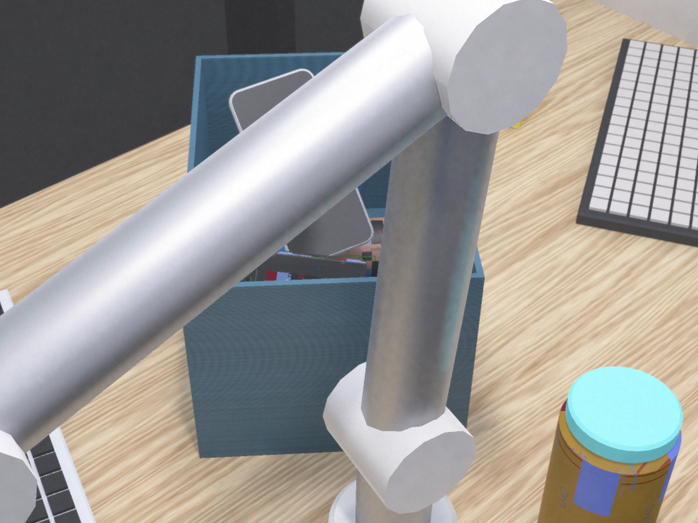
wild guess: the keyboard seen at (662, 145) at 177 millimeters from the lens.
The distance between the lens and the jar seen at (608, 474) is 647 millimeters.
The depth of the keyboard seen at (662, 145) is 1106 millimeters.
